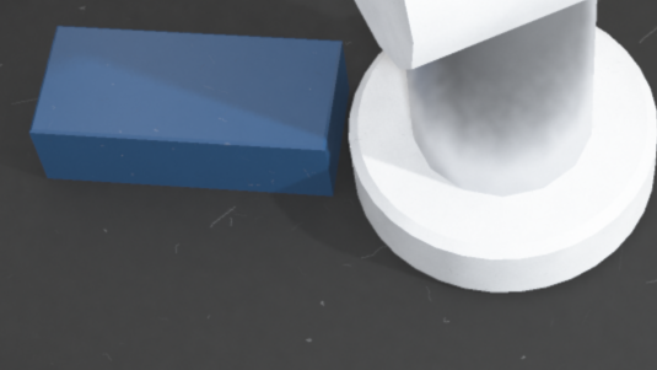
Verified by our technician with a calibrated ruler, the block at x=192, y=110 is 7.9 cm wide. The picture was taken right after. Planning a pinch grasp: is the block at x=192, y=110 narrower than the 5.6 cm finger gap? Nope
